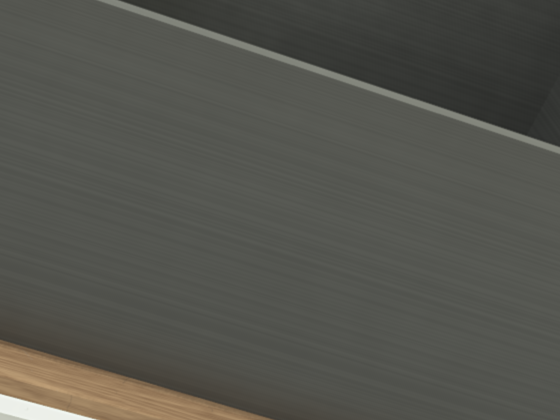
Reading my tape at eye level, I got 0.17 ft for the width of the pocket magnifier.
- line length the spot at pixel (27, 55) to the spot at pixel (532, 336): 1.3 ft.
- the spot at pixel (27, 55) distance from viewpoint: 8.6 ft.
